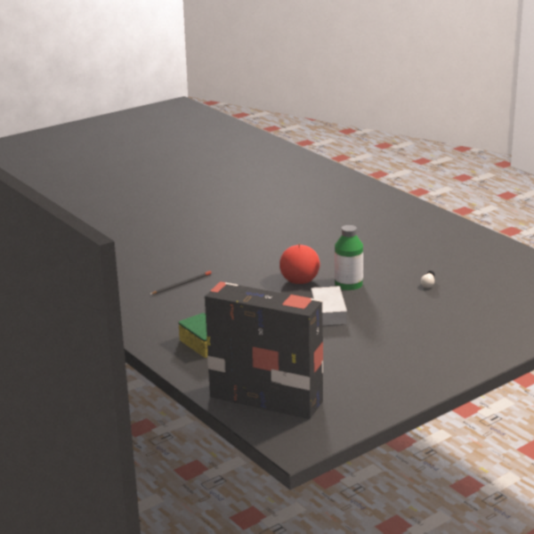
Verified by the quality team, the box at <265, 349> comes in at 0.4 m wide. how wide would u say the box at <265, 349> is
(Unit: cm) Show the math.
Physical span = 40.0 cm (from the question)
No estimate is needed, so the answer is 40.0 cm.
